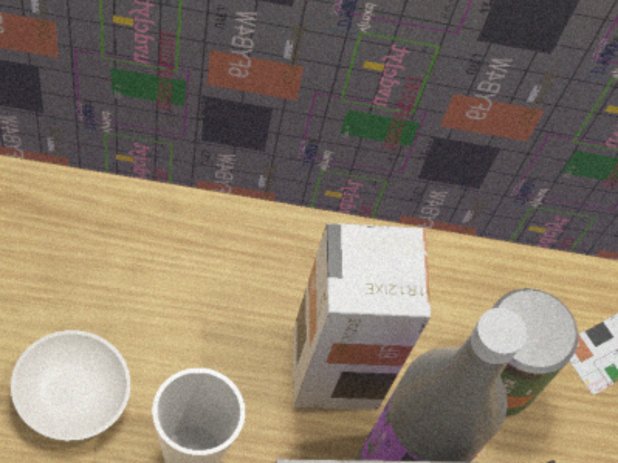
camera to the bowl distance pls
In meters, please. Approx. 0.969 m.
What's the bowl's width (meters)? Approx. 0.094 m.
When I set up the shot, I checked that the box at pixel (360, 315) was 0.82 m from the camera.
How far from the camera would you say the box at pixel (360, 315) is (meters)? 0.82 m.
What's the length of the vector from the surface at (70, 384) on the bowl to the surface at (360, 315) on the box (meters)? Approx. 0.281 m.
